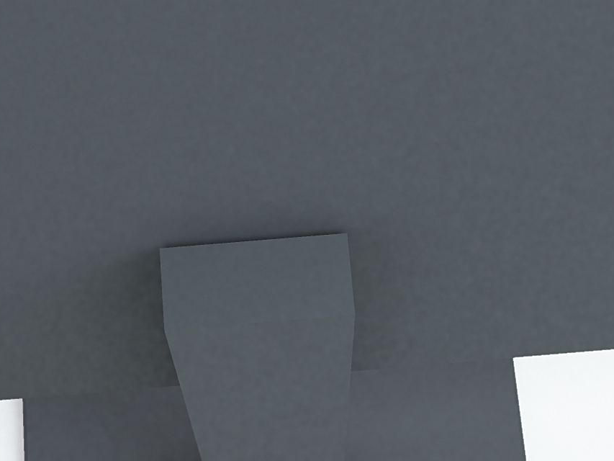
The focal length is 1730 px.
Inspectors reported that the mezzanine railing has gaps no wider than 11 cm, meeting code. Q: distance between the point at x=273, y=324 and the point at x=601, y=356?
31.8 cm
